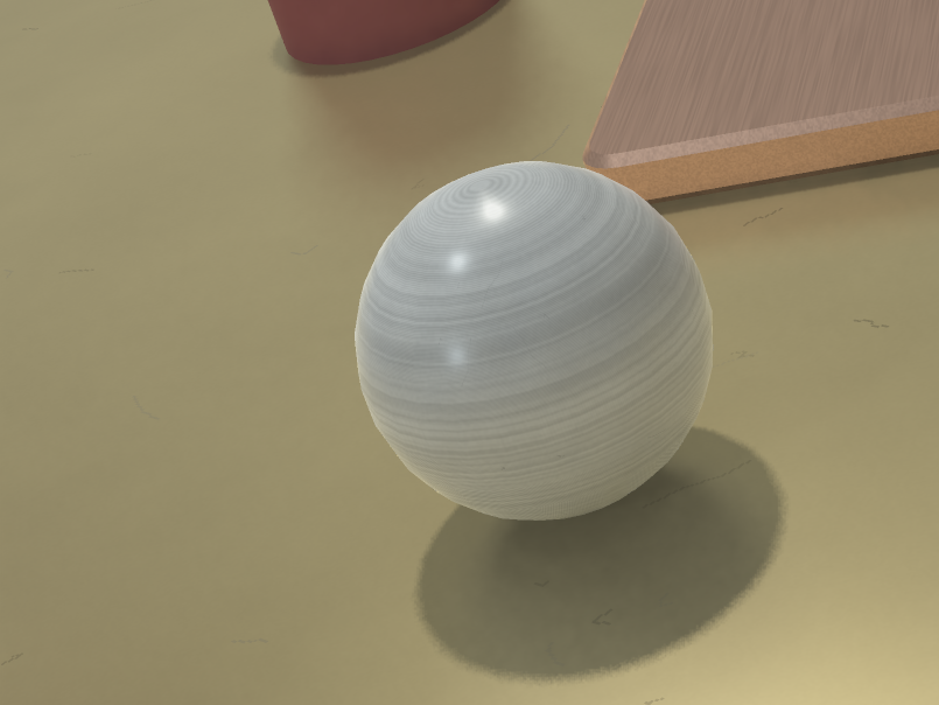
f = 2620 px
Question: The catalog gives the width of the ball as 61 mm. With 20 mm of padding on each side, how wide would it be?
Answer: 101 mm

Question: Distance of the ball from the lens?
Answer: 428 mm

